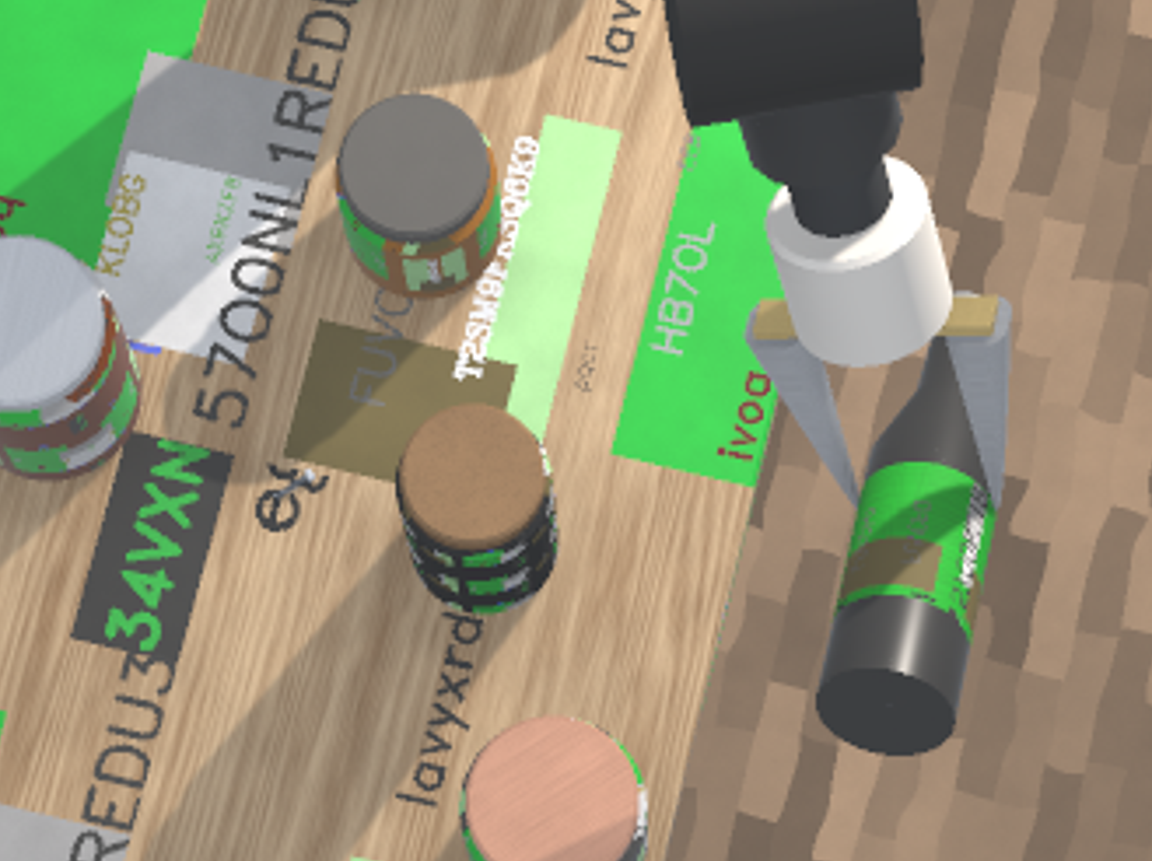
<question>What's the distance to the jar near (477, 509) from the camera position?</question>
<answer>About 2 m</answer>
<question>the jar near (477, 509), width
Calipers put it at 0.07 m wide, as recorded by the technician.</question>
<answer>0.07 m</answer>
